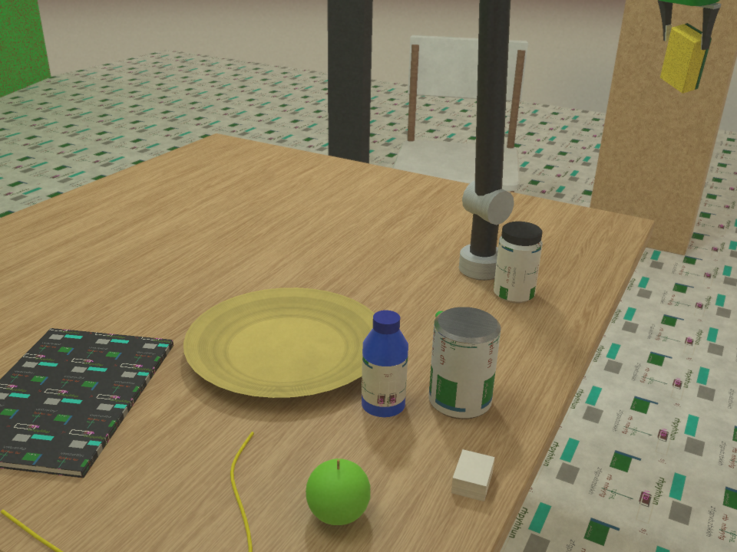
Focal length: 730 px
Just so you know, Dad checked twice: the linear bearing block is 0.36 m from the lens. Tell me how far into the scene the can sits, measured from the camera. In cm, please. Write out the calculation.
Physical size ≈ 7.1 cm
Edges: (431, 360), (496, 365)
Size in the image = √((496 − 431)² + (365 − 360)²) = 65 px
Depth = focal length × physical size / size in the image = 730 × 7.1 / 65 = 79.7 cm
